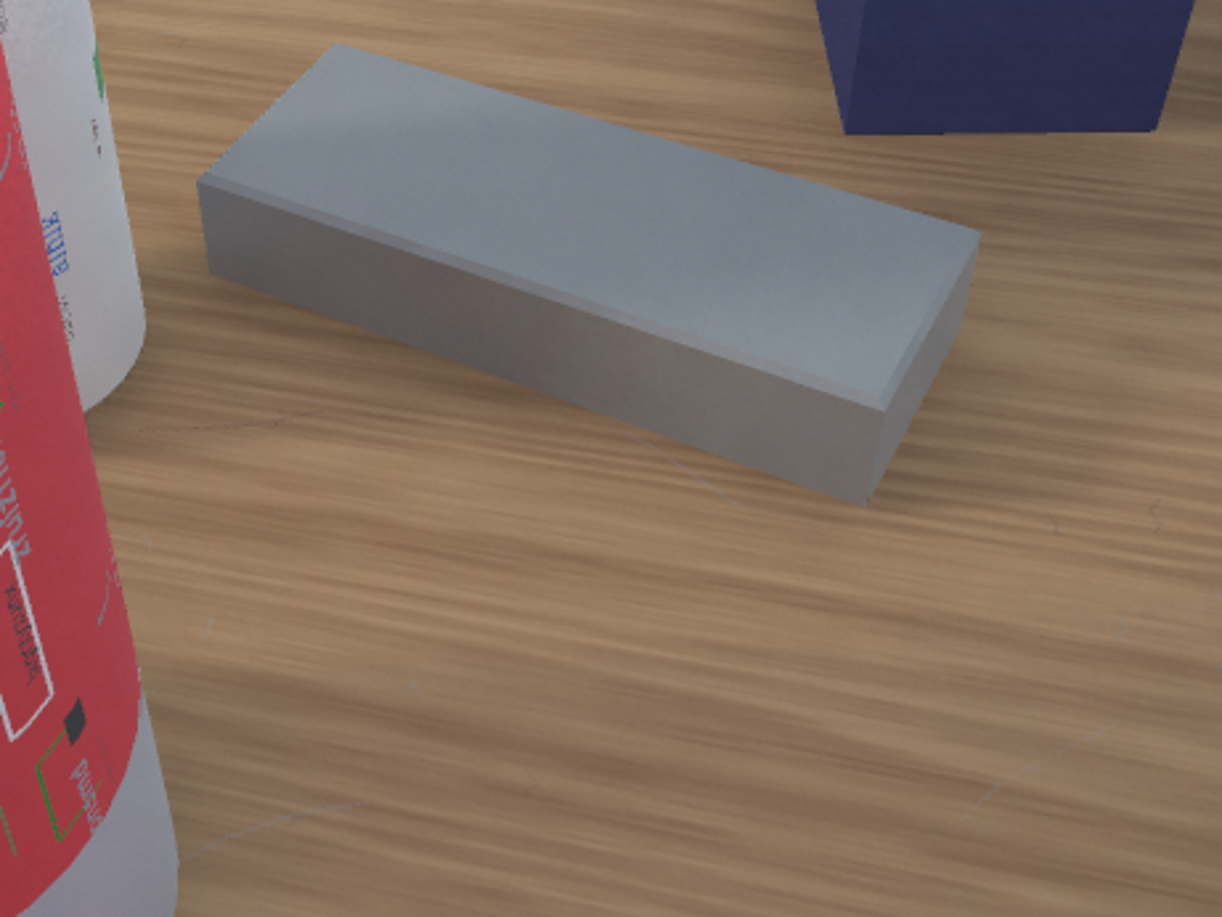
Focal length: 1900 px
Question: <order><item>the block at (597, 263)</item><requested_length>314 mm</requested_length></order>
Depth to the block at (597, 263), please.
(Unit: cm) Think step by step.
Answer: Actual span ~ 12.7 cm
Edges: (249, 129), (933, 374)
Apparent span = sqrt((933 - 249)**2 + (374 - 129)**2) = 727 px
Depth = focal length * actual span / apparent span = 1900 * 12.7 / 727 = 33.2 cm
